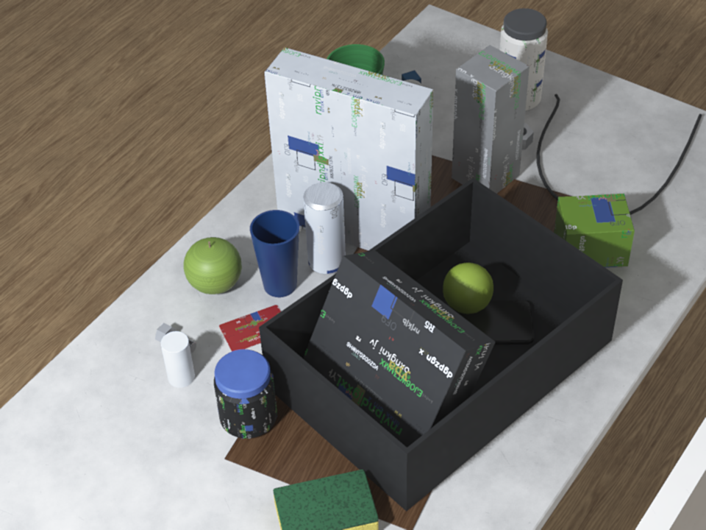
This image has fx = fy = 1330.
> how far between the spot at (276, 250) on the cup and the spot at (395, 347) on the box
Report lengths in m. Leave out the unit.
0.25
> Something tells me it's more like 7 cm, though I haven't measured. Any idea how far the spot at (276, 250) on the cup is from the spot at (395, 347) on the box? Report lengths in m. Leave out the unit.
0.25
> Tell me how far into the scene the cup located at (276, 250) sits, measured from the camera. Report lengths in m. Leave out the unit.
1.75
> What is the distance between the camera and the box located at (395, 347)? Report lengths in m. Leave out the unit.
1.59
